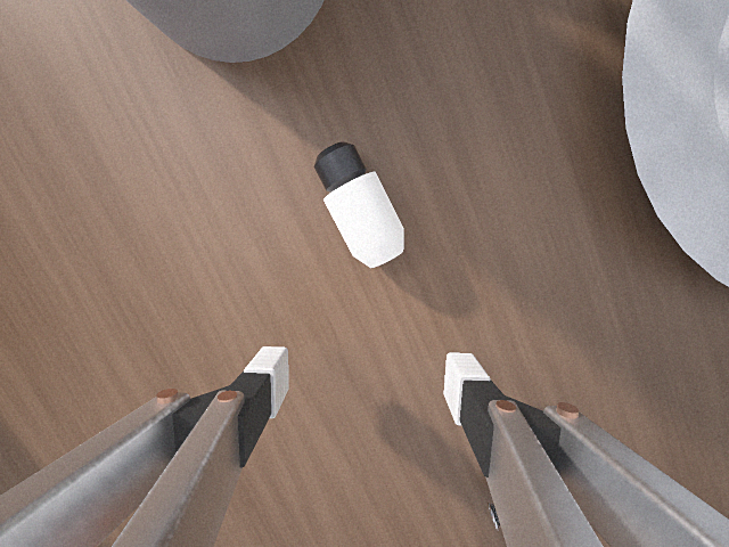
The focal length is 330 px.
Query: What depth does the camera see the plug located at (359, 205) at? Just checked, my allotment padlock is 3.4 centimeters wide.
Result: Roughly 10.9 centimeters from the viewpoint.
